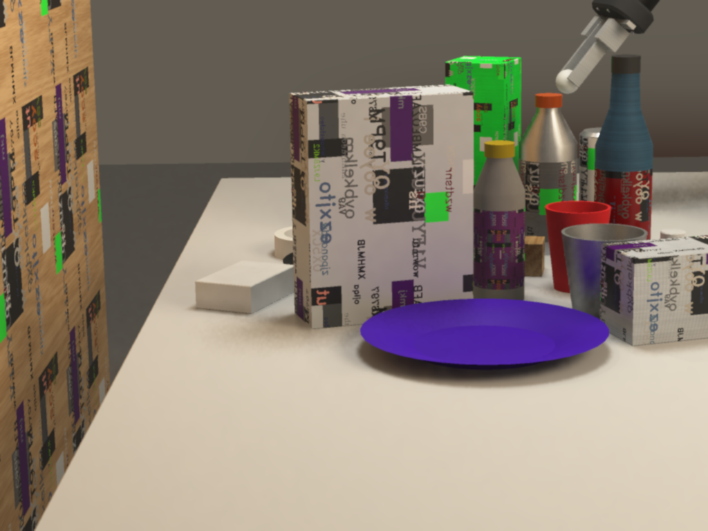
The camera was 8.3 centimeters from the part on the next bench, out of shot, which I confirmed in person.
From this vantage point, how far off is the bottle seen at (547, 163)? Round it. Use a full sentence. The camera depth at the bottle seen at (547, 163) is 178 centimeters.
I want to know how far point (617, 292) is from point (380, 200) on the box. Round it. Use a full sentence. The segment joining point (380, 200) on the box and point (617, 292) has a length of 23 centimeters.
